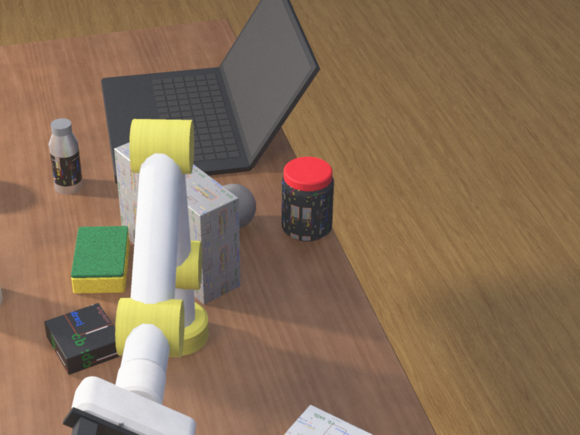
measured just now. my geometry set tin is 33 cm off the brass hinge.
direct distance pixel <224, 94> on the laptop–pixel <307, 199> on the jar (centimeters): 42
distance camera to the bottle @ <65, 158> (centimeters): 172
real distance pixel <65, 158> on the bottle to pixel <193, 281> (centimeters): 41
